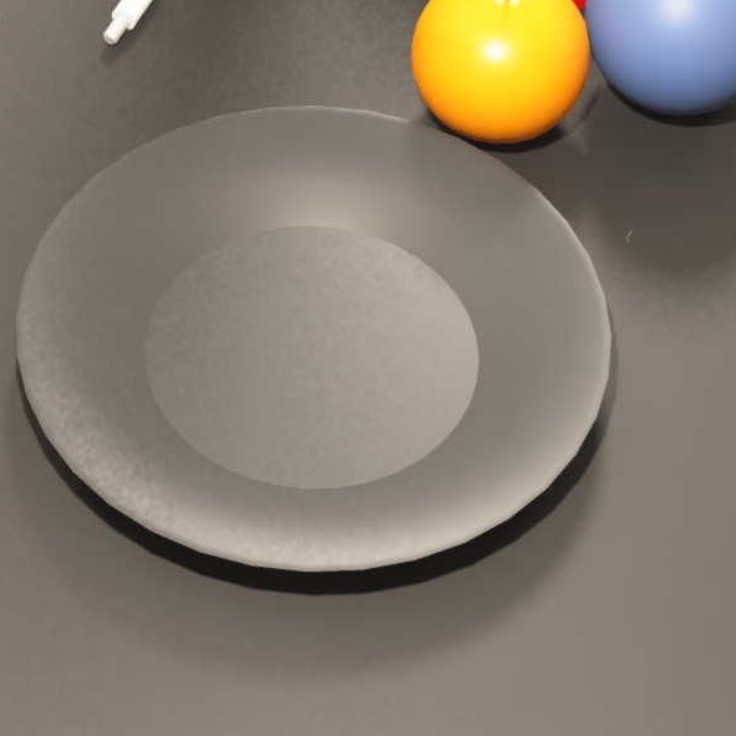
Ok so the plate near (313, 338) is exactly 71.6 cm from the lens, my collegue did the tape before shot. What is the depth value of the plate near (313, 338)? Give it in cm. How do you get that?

Distance = 71.6 cm (as stated)
There's nothing to calculate: the depth is 71.6 cm.
